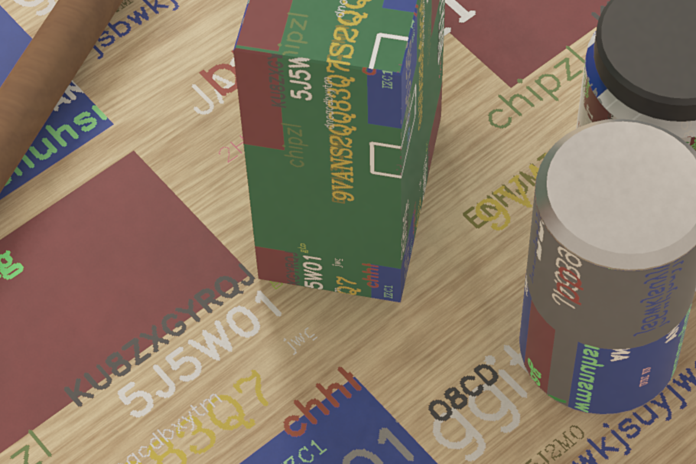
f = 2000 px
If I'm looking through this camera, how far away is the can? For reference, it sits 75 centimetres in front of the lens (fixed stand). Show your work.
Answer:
Depth ≈ 75.0 cm, as given
There's nothing to calculate: the depth is 75.0 cm.
